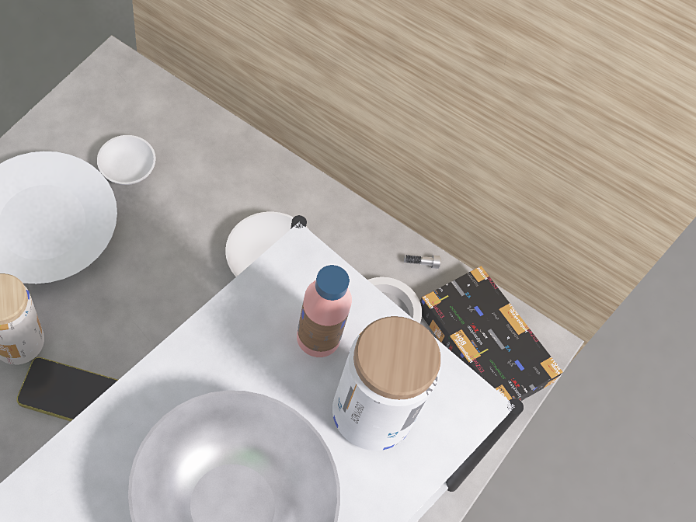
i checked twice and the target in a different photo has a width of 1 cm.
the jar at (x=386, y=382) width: 7.5 cm
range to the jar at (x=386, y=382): 83.8 cm
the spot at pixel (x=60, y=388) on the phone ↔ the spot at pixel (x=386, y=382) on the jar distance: 57.3 cm
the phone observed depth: 129.6 cm
